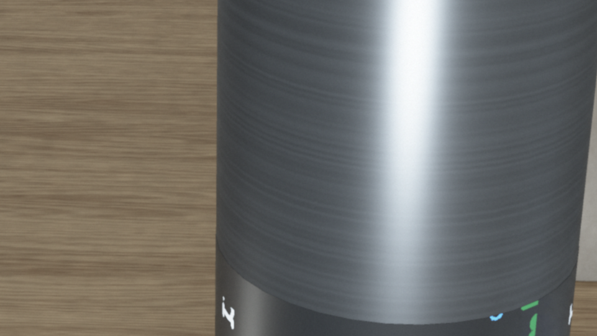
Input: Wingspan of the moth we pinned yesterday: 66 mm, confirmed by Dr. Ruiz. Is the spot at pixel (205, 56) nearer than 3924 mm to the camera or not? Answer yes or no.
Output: no
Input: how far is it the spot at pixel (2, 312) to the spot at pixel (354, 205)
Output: 3175 mm
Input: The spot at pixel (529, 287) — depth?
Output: 391 mm
